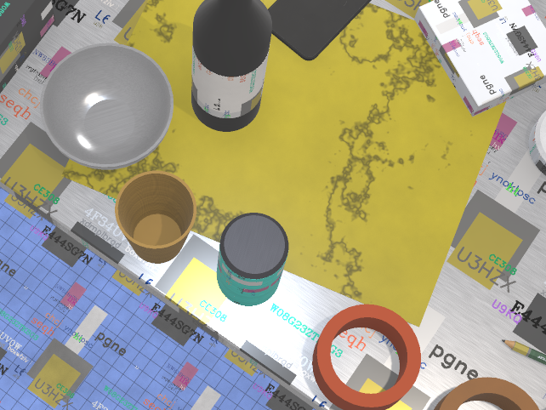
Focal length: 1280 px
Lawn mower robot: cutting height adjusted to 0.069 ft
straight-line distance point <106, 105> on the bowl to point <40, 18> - 0.4 ft
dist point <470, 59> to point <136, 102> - 1.2 ft
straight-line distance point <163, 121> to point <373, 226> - 0.8 ft
